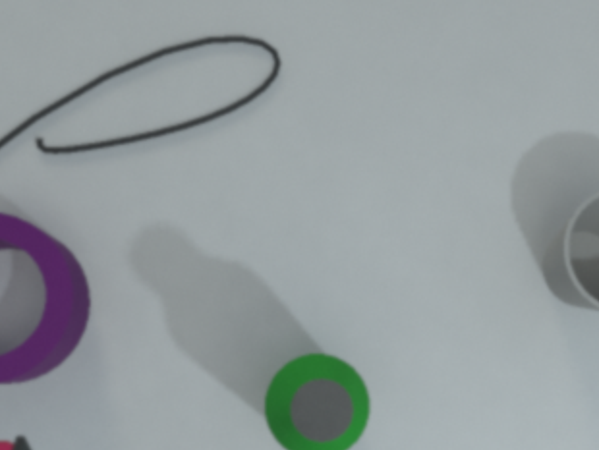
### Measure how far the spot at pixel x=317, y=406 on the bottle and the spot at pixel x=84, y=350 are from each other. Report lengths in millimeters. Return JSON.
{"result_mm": 237}

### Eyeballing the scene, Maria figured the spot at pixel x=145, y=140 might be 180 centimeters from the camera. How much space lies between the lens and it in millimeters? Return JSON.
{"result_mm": 590}

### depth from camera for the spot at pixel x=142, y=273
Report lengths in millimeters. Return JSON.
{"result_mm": 572}

